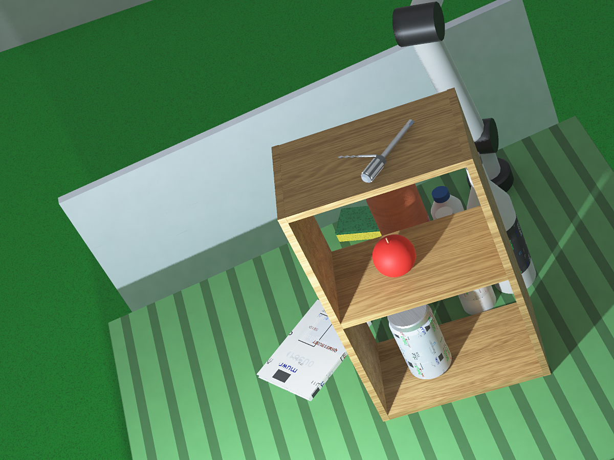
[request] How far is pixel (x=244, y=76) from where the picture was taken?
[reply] 4.32 metres
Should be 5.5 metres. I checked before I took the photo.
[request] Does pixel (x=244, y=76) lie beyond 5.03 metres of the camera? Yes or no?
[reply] yes
